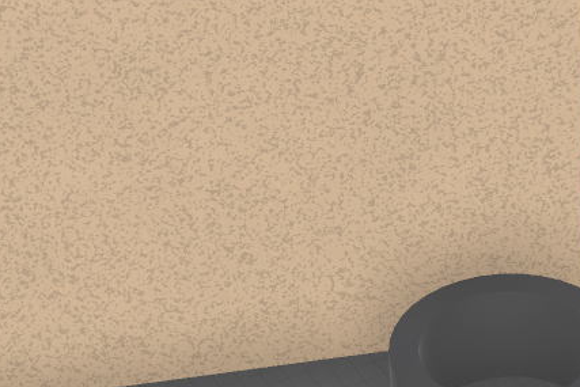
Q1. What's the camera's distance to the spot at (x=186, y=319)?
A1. About 5.4 feet.

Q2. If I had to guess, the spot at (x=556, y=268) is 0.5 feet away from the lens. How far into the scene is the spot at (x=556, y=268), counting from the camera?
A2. About 5.5 feet.

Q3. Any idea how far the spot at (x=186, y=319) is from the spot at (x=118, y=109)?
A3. About 0.4 feet.

